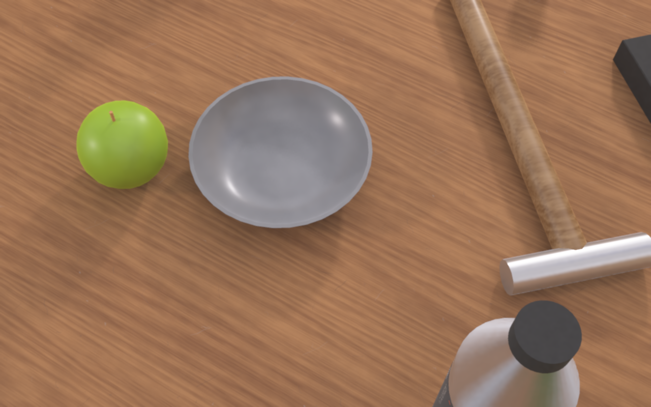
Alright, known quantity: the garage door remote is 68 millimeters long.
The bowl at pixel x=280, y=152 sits 639 millimeters from the camera.
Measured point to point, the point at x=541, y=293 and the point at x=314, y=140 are 217 millimeters apart.
